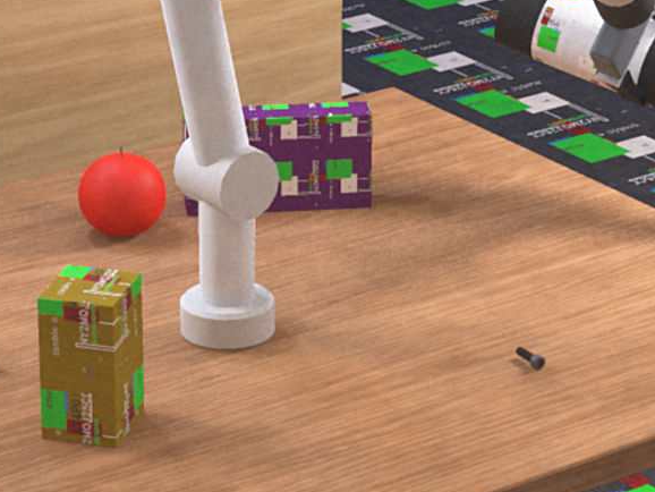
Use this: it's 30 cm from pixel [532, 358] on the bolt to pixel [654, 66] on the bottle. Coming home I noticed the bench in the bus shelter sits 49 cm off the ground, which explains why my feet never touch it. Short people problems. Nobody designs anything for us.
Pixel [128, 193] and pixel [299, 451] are 35 cm apart.
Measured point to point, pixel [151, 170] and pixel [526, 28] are 29 cm apart.
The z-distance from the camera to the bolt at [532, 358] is 211 cm.
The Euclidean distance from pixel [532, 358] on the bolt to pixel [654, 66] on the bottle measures 30 cm.
